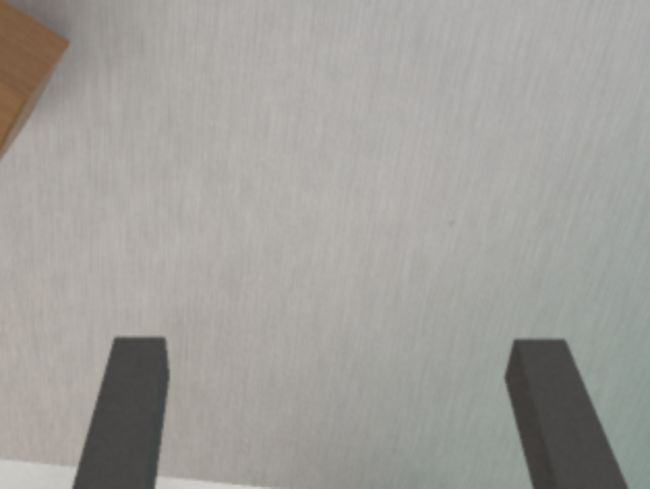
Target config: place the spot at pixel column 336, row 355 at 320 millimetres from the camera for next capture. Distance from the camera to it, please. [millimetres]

299

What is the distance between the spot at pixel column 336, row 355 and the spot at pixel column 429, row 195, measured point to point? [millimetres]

66

